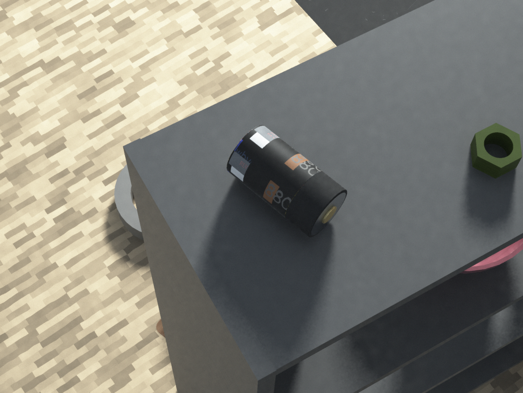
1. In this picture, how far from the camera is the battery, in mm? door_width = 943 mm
roughly 525 mm
